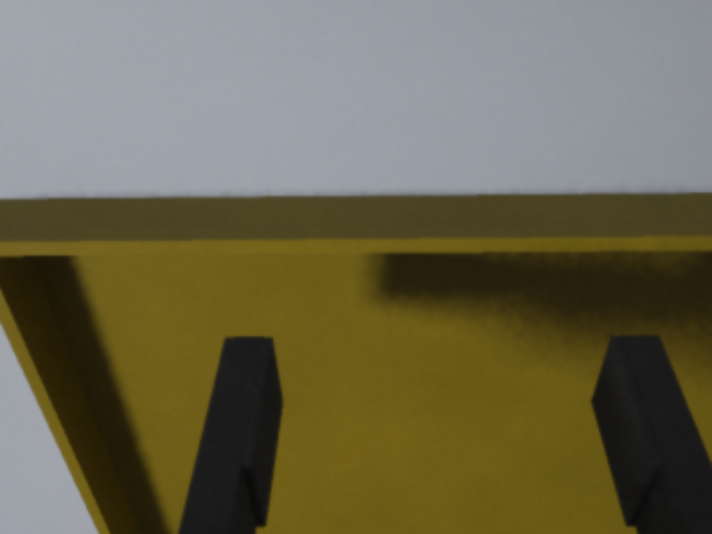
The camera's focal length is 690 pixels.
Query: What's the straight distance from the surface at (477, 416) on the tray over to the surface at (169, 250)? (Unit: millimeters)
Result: They're about 99 millimeters apart.
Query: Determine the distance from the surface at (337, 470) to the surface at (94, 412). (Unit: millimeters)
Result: I'd say 73 millimeters.
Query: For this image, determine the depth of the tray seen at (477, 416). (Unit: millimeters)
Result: Roughly 195 millimeters.
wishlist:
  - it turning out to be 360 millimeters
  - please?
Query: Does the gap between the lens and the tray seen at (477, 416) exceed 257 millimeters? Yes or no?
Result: no
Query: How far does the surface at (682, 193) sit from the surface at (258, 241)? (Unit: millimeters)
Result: Just about 95 millimeters.
